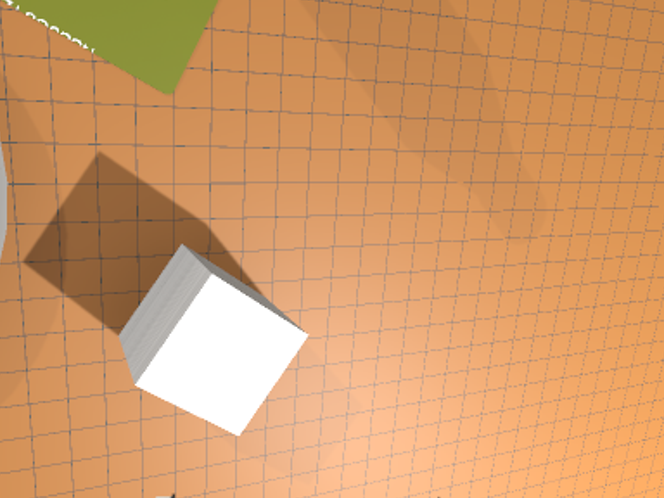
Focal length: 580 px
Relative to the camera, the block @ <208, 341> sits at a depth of 22.7 cm.
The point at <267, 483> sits 32.1 cm from the camera.
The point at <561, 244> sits 38 cm from the camera.
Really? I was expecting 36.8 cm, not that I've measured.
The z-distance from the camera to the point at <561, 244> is 38 cm.
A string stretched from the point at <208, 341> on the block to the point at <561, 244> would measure 24.9 cm.
